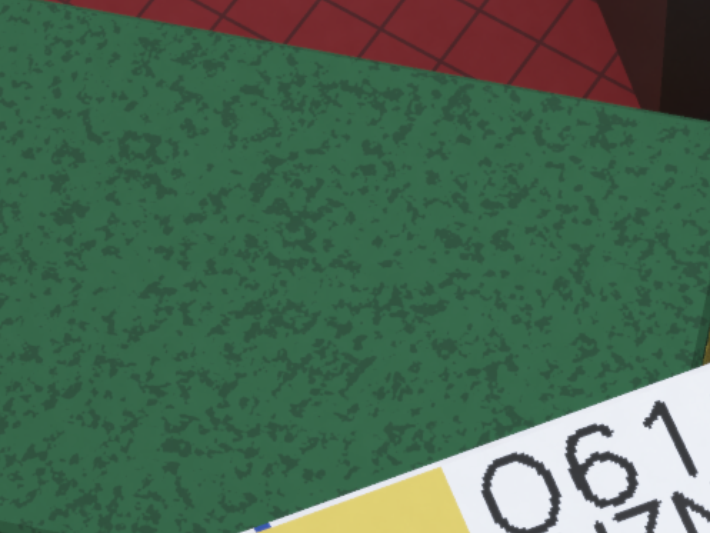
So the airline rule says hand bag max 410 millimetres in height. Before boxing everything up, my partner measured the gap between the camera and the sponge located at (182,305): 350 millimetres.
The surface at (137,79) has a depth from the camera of 363 millimetres.
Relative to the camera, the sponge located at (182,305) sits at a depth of 350 millimetres.
